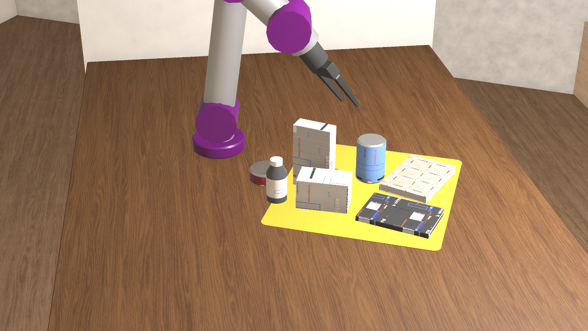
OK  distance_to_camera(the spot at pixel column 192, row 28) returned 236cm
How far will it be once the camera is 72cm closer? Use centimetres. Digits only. 164
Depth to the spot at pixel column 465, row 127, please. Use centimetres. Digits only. 203
